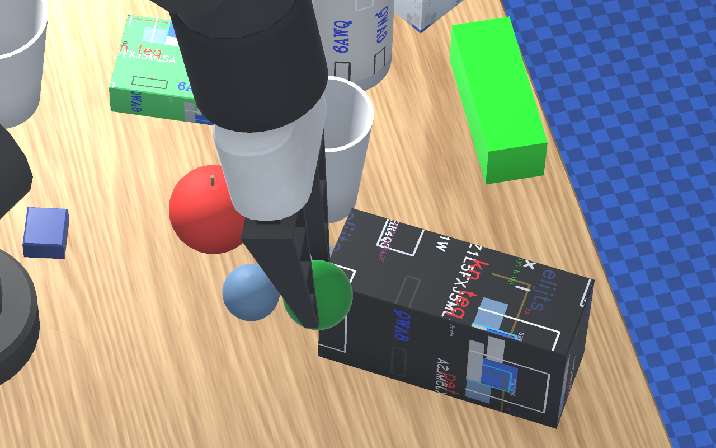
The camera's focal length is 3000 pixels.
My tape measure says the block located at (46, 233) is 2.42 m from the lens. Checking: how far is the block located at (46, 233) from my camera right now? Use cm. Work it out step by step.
Depth = 242.0 cm, as given
Answer: 242.0 cm
